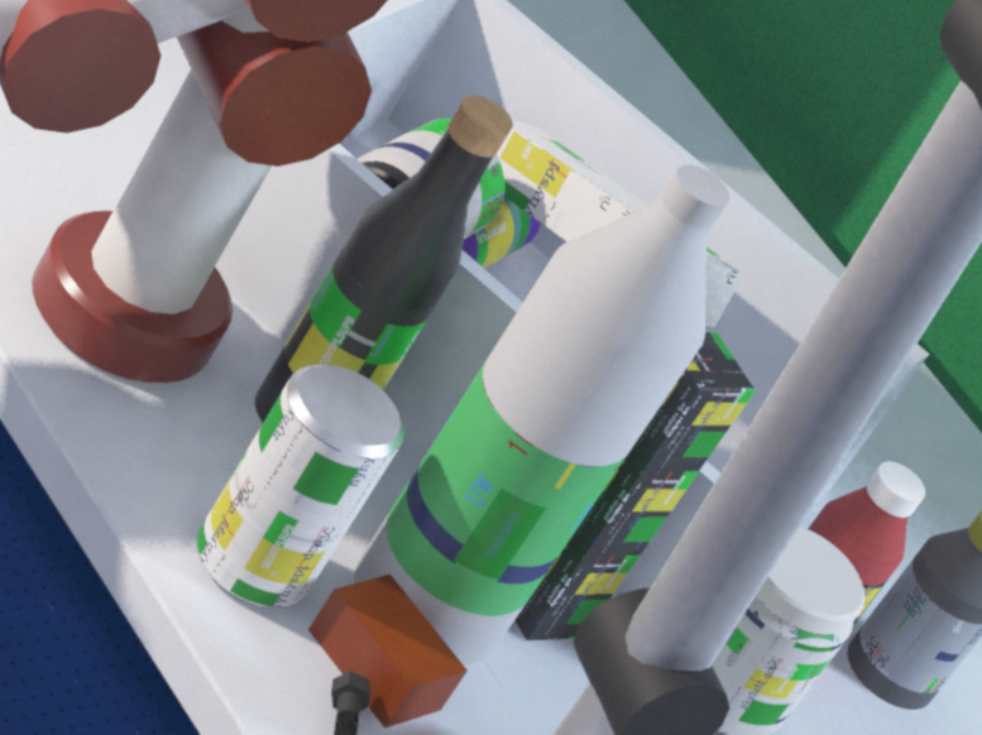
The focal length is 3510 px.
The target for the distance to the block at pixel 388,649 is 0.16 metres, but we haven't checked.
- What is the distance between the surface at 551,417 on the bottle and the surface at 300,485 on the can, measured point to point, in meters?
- 0.13 metres
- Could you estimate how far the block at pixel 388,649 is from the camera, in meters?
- 1.81 metres
